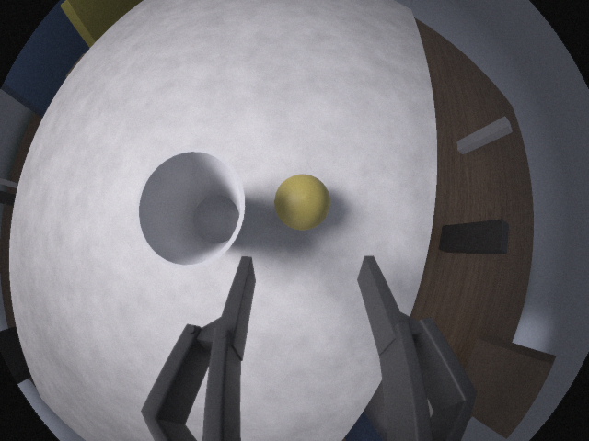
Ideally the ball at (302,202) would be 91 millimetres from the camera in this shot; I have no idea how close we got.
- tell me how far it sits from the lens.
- 174 millimetres
